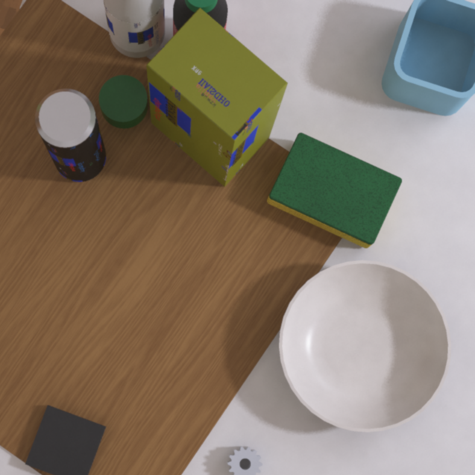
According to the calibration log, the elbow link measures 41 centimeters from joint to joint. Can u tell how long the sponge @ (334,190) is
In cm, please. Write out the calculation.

Depth ~ 91.4 cm
Opposite edges: (282, 167), (386, 214)
Size in pixels = sqrt((386 - 282)**2 + (214 - 167)**2) = 114 px
Focal length ~ 930 px
Real size = depth * size in pixels / focal length = 91.4 * 114 / 930 = 11.2 cm
